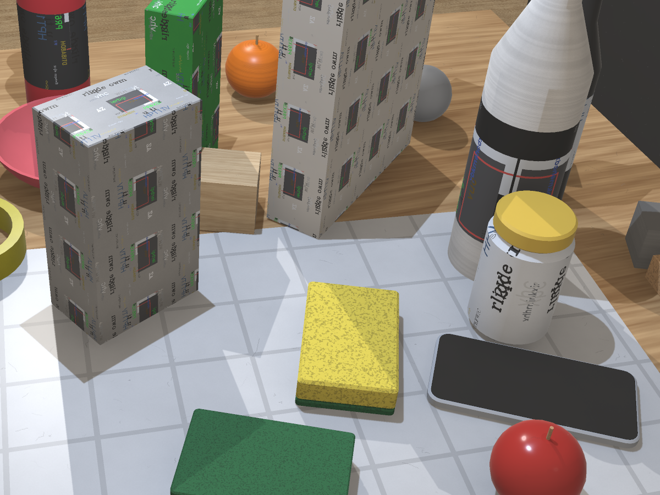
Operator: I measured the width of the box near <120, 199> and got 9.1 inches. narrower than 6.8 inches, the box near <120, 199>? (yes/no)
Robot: no
